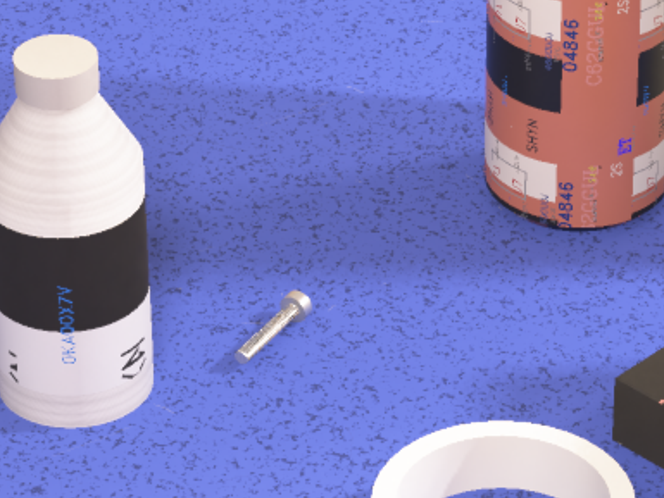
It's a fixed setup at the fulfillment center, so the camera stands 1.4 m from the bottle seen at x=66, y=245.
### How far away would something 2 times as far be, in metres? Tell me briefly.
That comes to 2.8 m.

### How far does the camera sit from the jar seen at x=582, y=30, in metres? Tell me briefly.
Seen from the camera, the jar seen at x=582, y=30 lies at a depth of 1.49 m.

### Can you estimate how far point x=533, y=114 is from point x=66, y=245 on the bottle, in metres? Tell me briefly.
Measured point to point, point x=66, y=245 on the bottle and point x=533, y=114 are 0.22 m apart.

